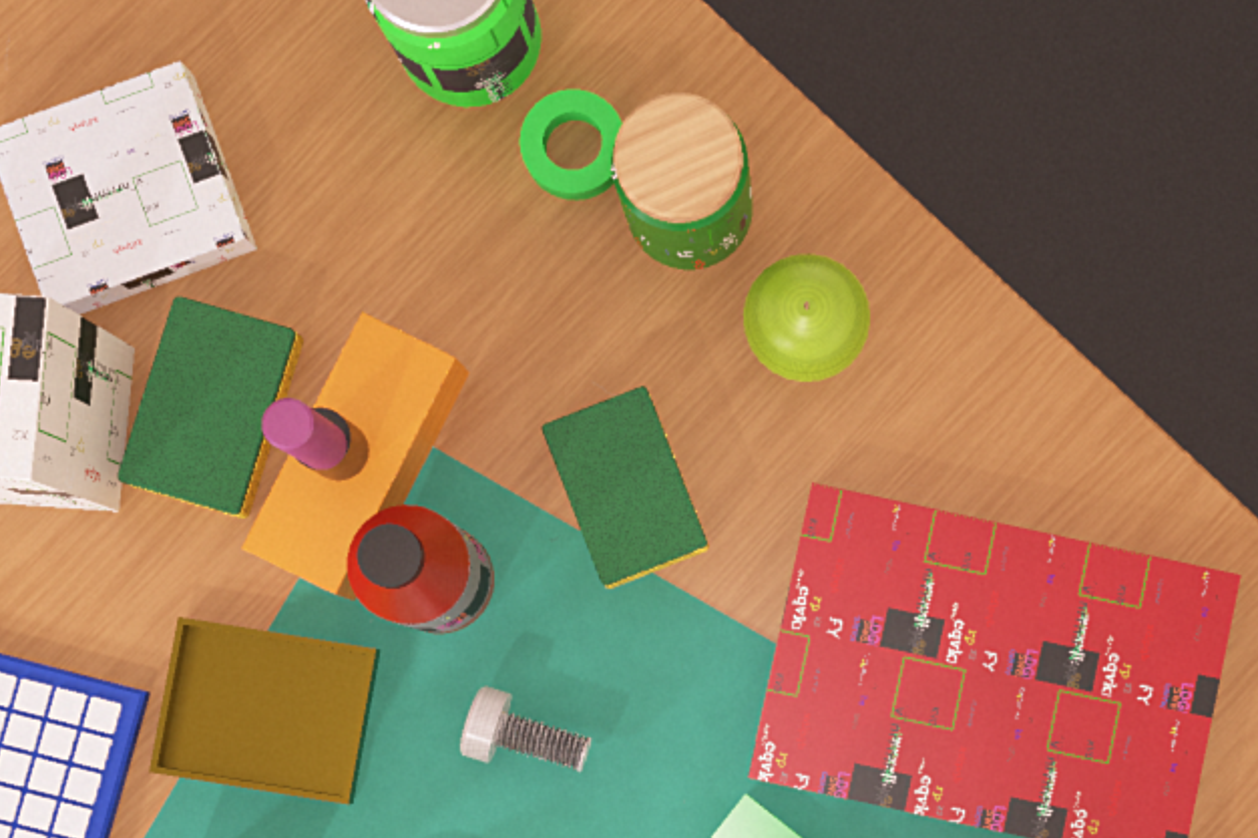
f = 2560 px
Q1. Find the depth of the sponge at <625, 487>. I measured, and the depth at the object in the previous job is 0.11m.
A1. 1.35m, roughly.

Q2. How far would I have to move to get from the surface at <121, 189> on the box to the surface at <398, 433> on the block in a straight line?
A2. It's about 0.2m.

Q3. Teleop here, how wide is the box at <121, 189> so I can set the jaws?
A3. Approximately 0.11m.

